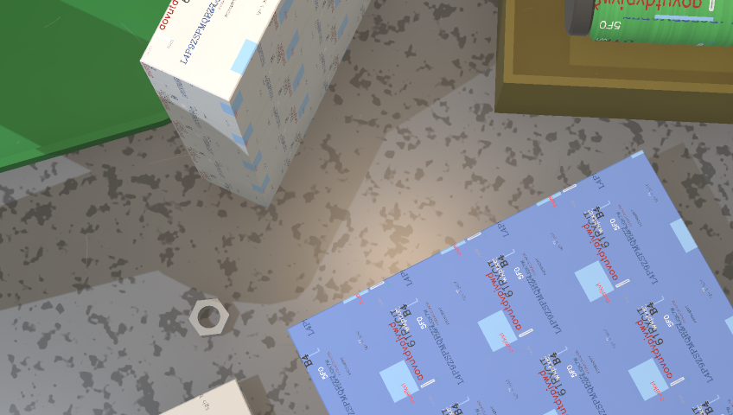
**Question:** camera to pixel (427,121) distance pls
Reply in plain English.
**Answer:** 40.5 in from the camera.

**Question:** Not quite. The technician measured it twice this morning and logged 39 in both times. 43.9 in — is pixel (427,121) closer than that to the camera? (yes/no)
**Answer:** Yes

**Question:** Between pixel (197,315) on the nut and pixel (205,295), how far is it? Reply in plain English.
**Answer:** I get 0.8 in.

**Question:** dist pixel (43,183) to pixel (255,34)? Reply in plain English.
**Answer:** I get 12.6 in.

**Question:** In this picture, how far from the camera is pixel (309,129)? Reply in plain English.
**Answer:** That's 39 in.

